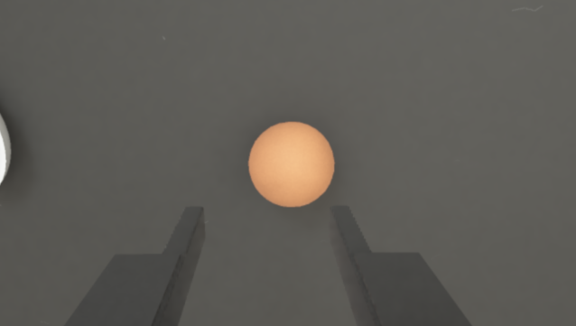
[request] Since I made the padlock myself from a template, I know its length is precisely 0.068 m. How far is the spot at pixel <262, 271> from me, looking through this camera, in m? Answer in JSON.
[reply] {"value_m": 0.241}
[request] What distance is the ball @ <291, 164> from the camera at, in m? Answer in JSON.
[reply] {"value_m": 0.167}
